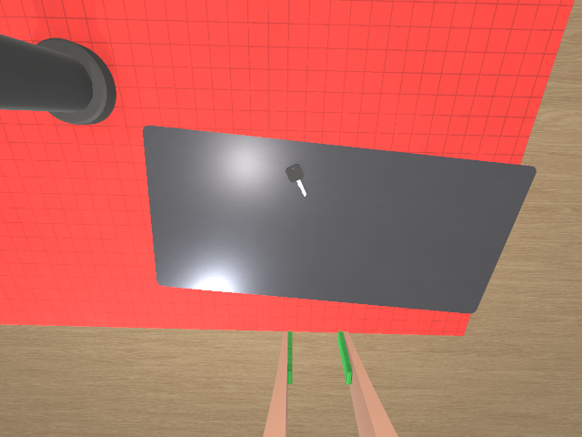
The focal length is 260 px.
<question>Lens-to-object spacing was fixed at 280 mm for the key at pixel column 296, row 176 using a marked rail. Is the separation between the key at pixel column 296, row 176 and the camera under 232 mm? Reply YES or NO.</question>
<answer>NO</answer>
